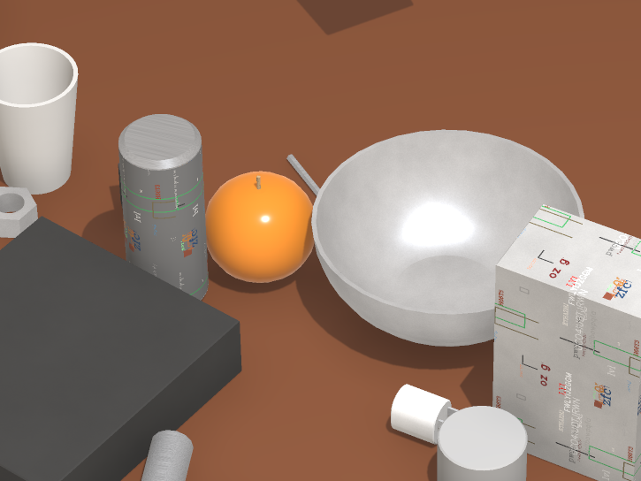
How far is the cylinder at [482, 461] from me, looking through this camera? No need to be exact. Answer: 2.3 meters.
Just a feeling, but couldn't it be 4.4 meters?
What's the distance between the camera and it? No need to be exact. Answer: 2.3 meters.
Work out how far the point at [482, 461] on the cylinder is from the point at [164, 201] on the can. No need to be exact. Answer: 0.3 meters.
